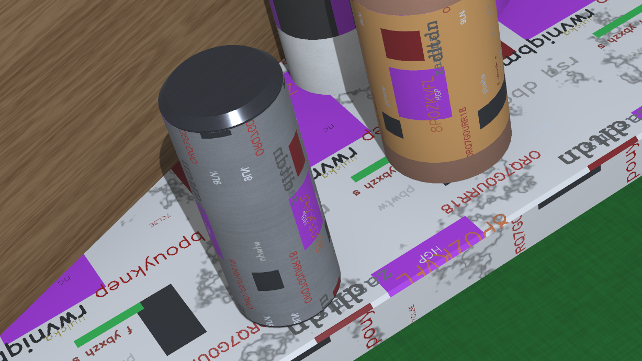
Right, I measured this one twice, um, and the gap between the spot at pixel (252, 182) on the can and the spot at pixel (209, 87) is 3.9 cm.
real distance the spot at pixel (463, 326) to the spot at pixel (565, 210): 67.5 cm
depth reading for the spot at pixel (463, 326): 121 cm
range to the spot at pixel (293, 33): 59.3 cm
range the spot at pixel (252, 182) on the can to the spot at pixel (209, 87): 3.9 cm
